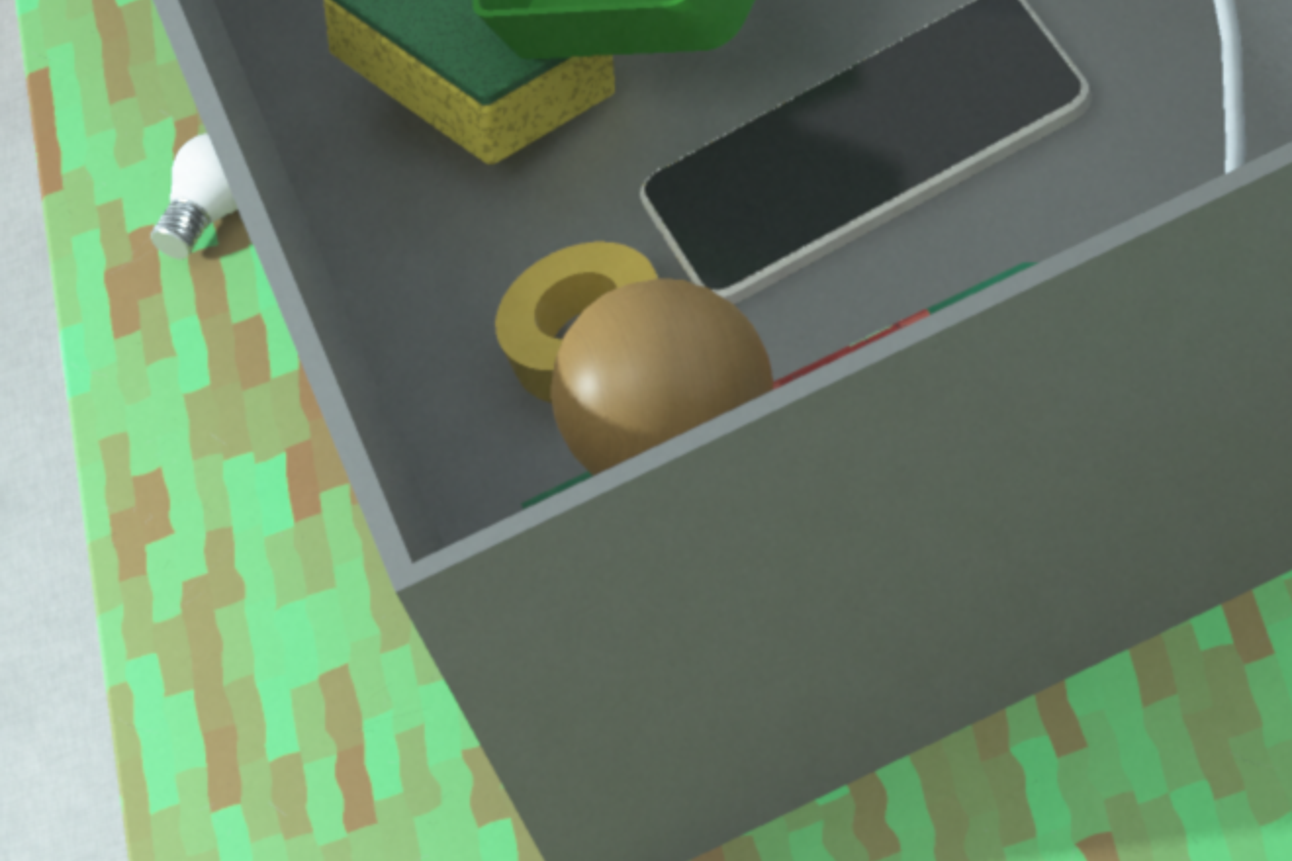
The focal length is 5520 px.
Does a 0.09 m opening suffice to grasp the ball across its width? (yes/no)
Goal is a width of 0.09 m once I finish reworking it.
Yes.

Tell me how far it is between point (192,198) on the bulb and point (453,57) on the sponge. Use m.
Just about 0.12 m.

